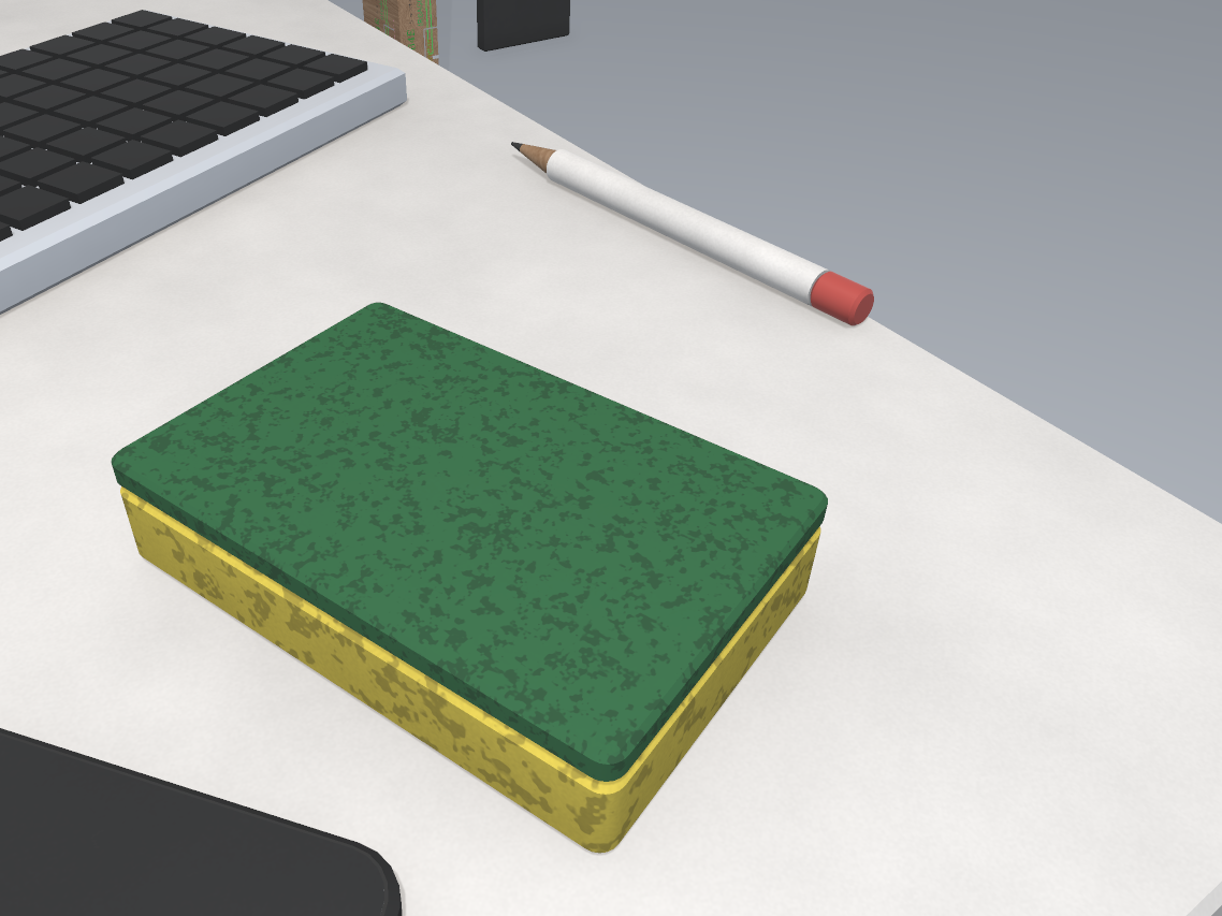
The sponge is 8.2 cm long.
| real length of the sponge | 8.2 cm |
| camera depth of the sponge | 12.8 cm |
